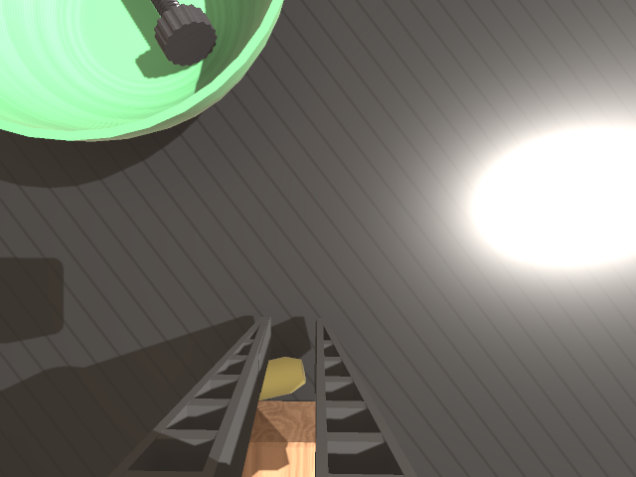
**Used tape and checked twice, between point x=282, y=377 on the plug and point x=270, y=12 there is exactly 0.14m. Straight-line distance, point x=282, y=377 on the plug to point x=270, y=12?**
0.14m

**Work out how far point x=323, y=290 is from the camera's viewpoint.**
0.16m

